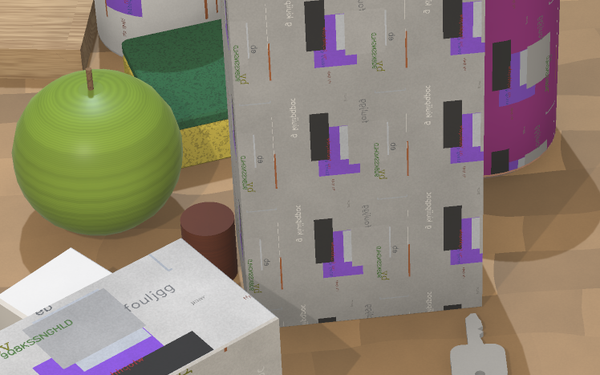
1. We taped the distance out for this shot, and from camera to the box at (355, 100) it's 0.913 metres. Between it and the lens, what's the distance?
0.913 metres
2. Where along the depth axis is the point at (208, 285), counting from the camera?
0.895 metres
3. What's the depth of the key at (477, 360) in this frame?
0.955 metres
